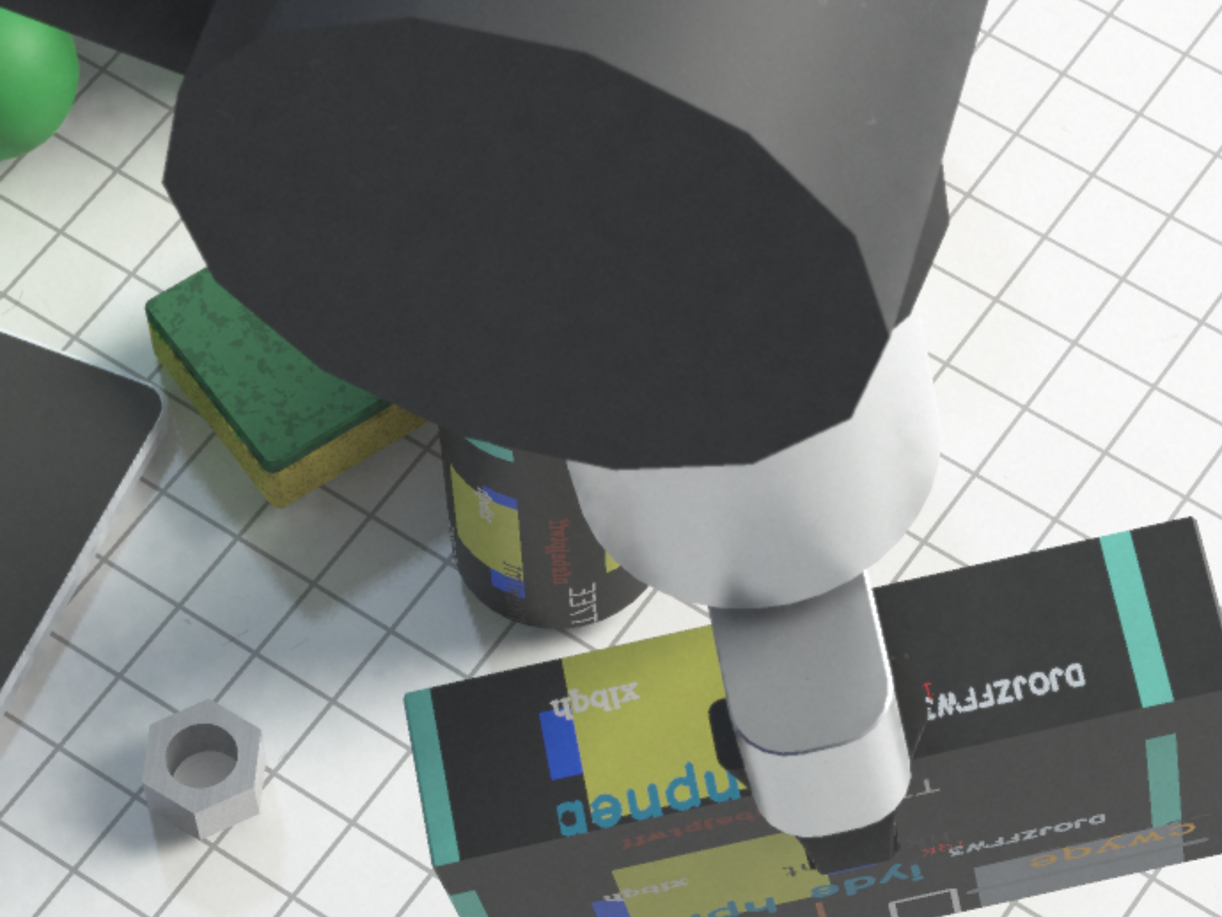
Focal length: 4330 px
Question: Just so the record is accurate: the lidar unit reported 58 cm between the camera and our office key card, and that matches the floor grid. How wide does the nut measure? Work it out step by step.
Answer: Depth ≈ 123.1 cm
Edge pixels: (146, 794), (263, 743)
Span in pixels = √((263 - 146)² + (794 - 743)²) = 128 px
Physical span = depth × span in pixels / focal length = 123.1 × 128 / 4330 = 3.6 cm
